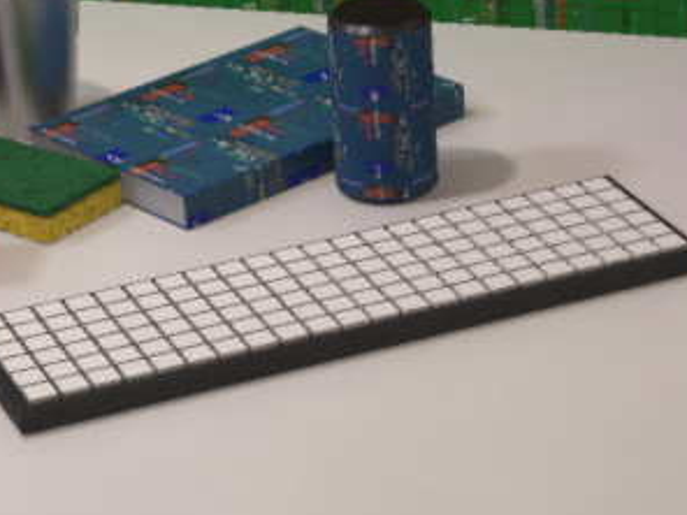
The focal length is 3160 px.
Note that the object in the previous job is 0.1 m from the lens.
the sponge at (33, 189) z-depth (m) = 2
